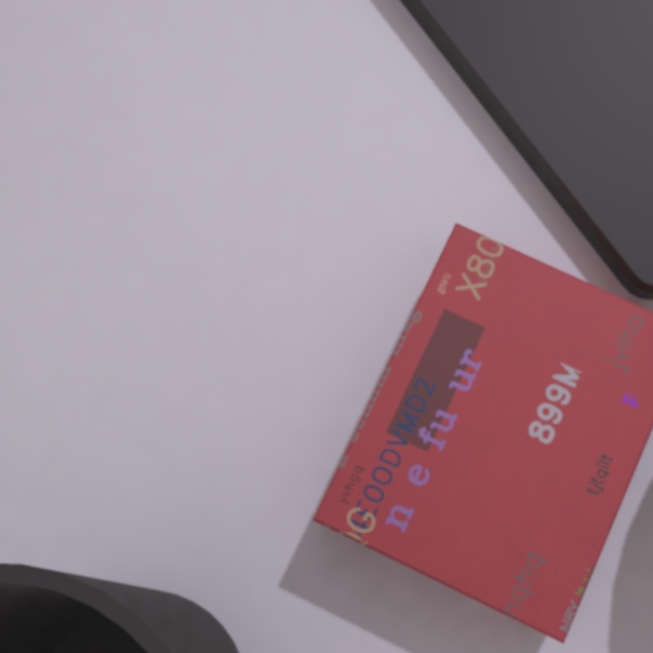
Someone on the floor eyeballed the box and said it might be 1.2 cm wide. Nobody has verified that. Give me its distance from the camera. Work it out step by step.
Actual size ~ 6.8 cm
Edge pixels: (384, 373), (627, 486)
Apparent size = sqrt((627 - 384)**2 + (486 - 373)**2) = 268 px
Focal length ~ 1000 px
Depth = focal length * actual size / apparent size = 1000 * 6.8 / 268 = 25.4 cm
